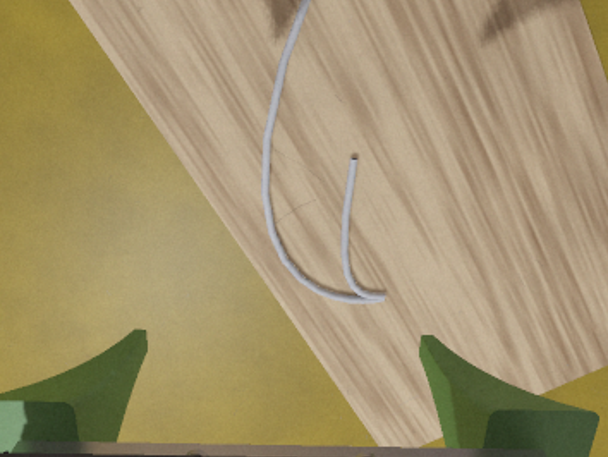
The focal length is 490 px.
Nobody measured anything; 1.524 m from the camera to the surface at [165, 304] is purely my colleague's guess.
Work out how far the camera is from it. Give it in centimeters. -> 30.5
